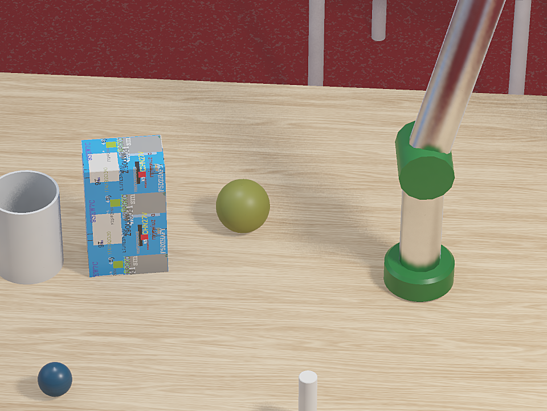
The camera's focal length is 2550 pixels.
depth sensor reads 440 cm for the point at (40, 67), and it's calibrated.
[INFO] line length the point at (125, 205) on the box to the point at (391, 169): 35 cm
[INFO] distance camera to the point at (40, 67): 440 cm
